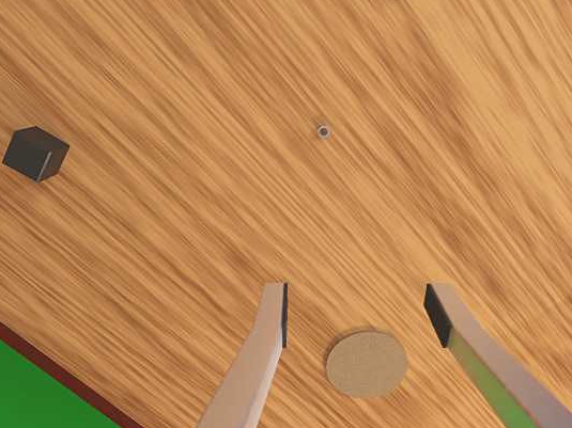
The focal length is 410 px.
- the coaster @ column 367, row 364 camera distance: 435mm
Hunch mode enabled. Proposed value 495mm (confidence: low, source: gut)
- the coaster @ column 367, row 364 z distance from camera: 435mm
